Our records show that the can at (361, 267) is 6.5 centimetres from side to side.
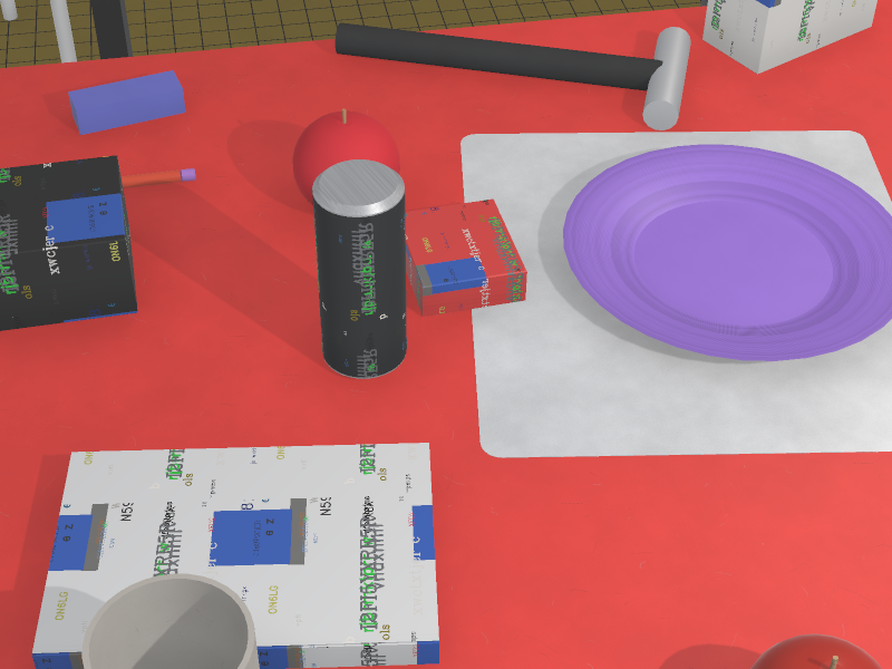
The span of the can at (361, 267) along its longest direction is 17.6 centimetres.
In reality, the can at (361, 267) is 6.5 centimetres wide.
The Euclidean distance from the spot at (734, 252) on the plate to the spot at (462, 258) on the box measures 24.3 centimetres.
